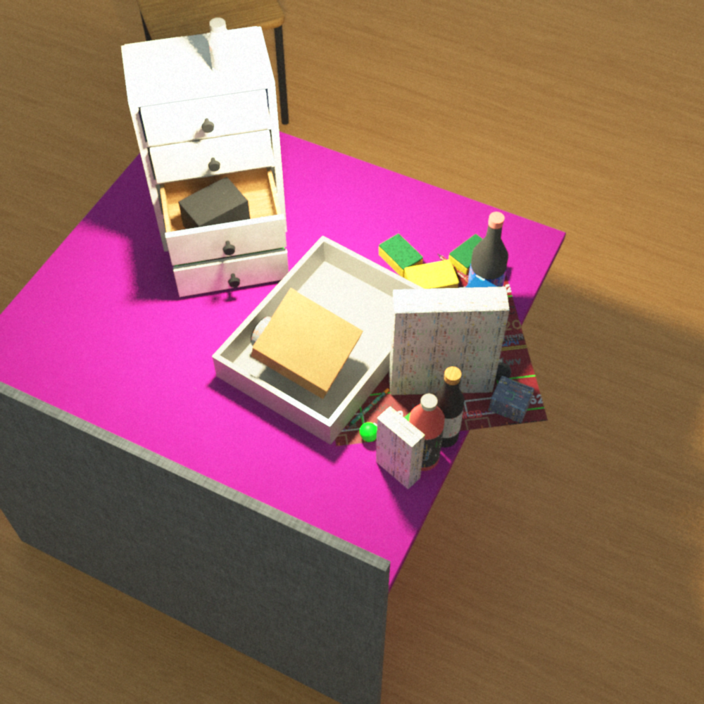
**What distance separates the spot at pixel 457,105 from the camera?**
About 3.76 m

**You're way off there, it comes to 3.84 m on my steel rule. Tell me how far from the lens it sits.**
3.84 m

